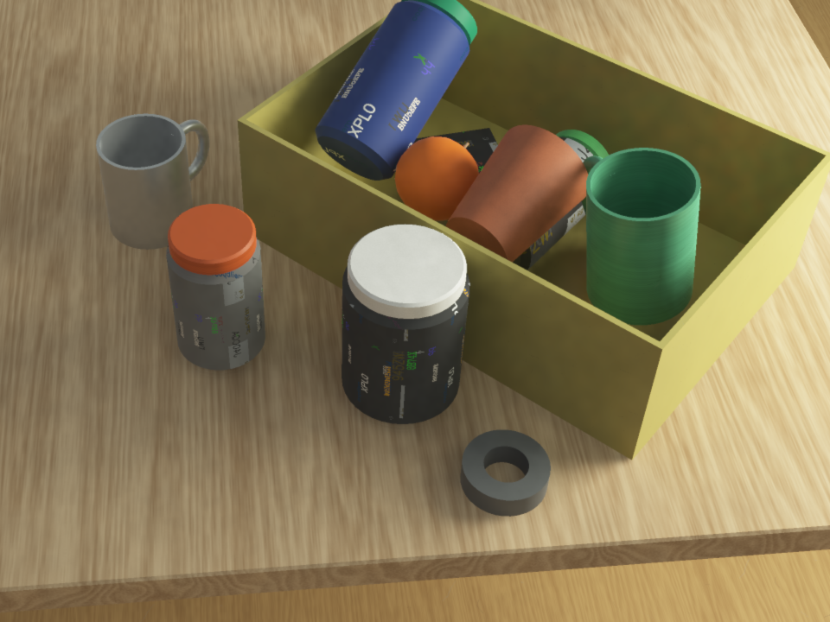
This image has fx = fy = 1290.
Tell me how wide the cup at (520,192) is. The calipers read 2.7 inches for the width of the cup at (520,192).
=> 2.7 inches.
